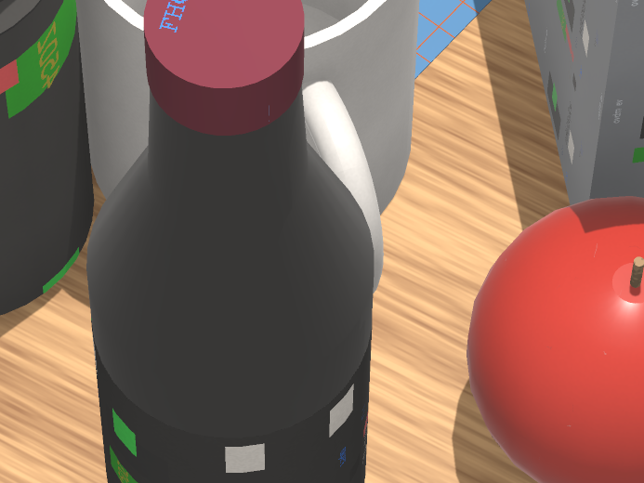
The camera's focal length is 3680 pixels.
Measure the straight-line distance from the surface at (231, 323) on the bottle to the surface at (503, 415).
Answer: Approximately 134 mm
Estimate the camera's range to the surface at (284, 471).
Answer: Approximately 790 mm
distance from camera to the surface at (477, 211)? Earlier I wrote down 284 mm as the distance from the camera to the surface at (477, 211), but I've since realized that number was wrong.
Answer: Approximately 930 mm
